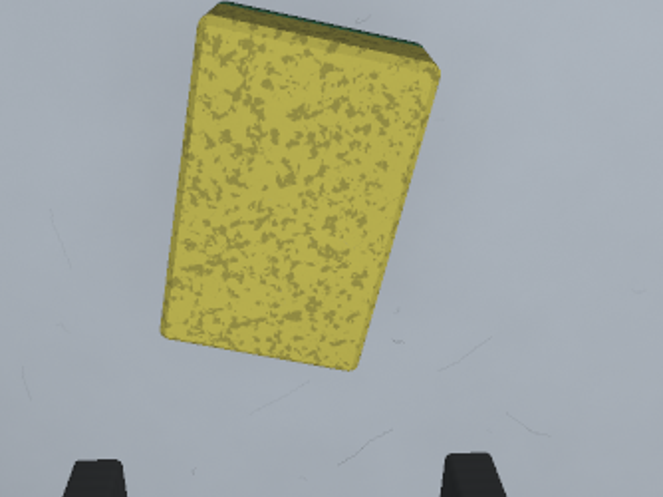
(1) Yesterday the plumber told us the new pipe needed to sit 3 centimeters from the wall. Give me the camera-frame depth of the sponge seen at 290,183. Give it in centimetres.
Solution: 17.6
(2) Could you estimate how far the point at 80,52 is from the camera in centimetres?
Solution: 19.3
